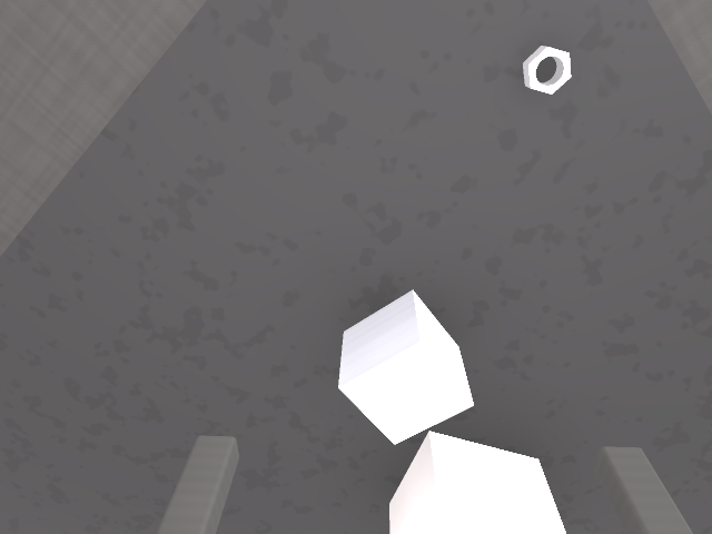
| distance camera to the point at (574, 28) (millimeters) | 113 |
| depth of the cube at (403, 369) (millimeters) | 128 |
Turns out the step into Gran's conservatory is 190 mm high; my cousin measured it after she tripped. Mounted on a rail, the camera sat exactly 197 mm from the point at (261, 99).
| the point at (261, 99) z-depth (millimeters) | 197 |
